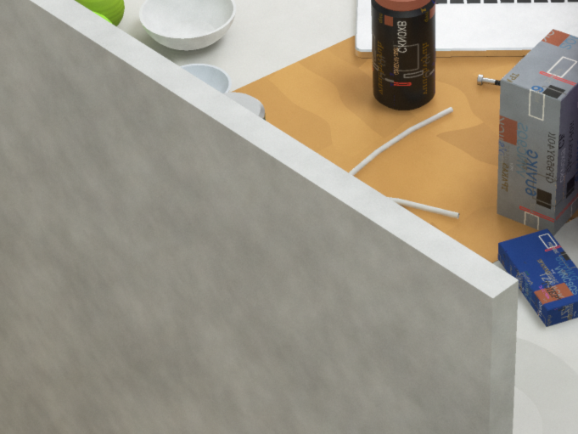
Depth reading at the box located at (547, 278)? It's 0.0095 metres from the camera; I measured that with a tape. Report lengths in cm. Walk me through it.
0.0095 metres can't be right, so I'll go by the picture.
Physical size ~ 5.7 cm
Endpoints: (524, 294), (571, 260)
Size in the image = sqrt((571 - 524)**2 + (294 - 260)**2) = 58 px
Focal length ~ 1890 px
Depth = focal length * physical size / size in the image = 1890 * 5.7 / 58 = 185.7 cm
